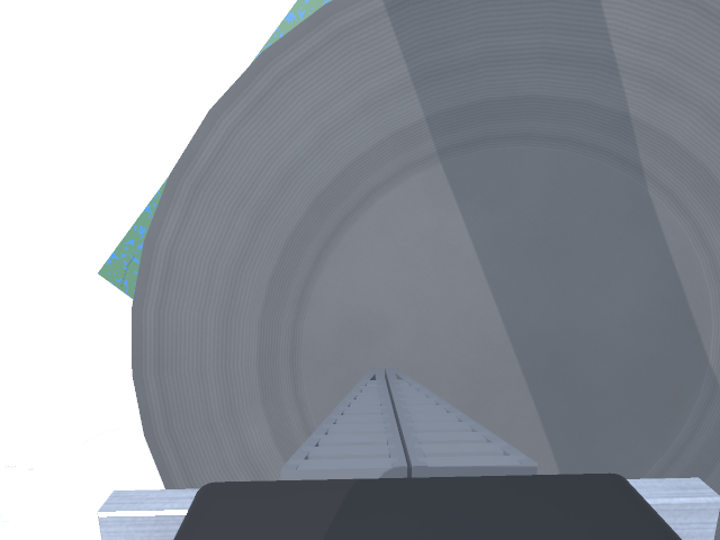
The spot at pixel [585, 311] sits 156 mm from the camera.
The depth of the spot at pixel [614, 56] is 131 mm.
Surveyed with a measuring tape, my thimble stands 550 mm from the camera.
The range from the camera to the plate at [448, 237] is 149 mm.
